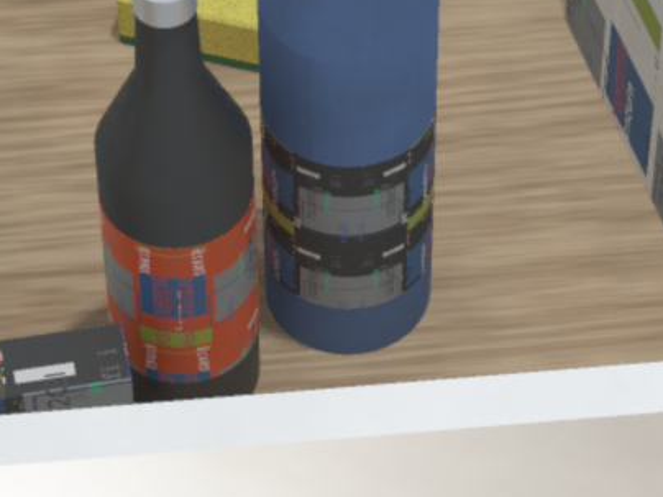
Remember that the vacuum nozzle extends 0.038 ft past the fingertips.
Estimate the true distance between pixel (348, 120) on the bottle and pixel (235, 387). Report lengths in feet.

0.6

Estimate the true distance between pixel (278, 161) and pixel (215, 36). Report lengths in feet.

0.7

